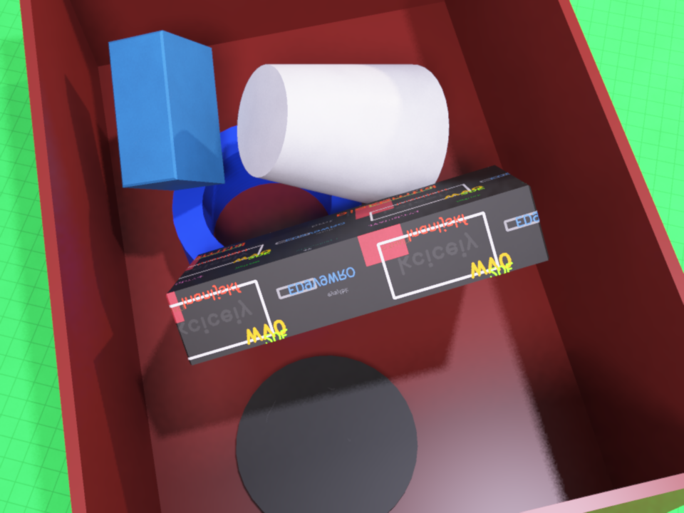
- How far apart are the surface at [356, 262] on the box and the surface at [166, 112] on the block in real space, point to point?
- Roughly 14.3 cm in a straight line.
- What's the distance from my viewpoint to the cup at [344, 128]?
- Roughly 44.6 cm from the viewpoint.
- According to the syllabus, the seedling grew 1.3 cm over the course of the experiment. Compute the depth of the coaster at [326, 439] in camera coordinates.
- Roughly 51.1 cm.
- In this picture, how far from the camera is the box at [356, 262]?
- About 39.8 cm.
